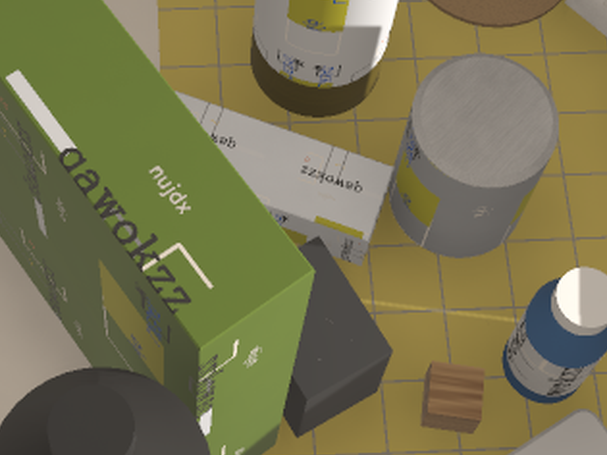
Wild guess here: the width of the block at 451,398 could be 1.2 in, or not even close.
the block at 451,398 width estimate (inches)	1.1
